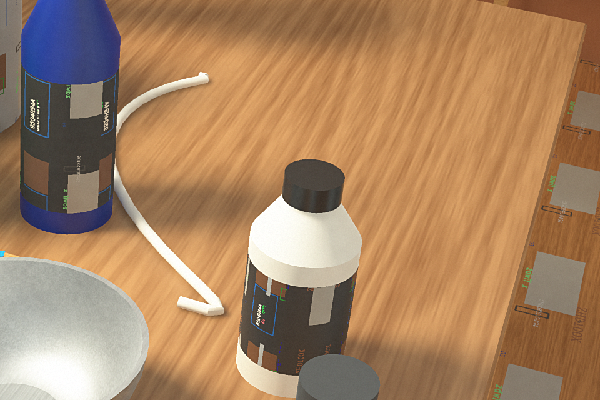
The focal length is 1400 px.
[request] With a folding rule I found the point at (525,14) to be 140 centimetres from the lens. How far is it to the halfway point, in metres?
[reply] 0.7
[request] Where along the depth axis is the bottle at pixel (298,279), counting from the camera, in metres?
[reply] 0.808
